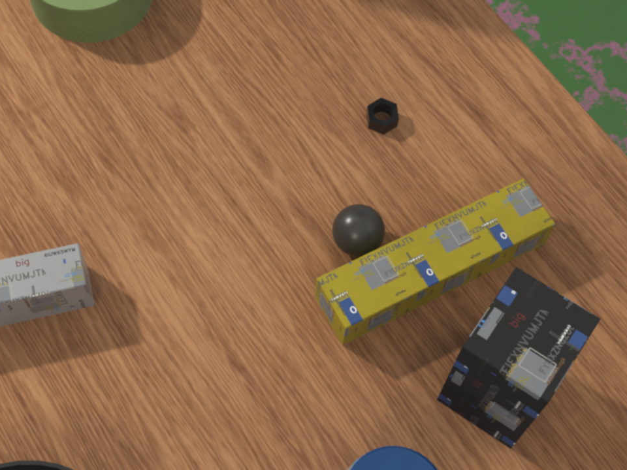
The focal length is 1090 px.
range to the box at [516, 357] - 0.728 metres
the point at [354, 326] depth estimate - 0.834 metres
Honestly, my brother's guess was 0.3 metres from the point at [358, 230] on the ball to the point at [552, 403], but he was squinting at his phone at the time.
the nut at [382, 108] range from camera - 0.947 metres
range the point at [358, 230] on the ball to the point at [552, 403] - 0.202 metres
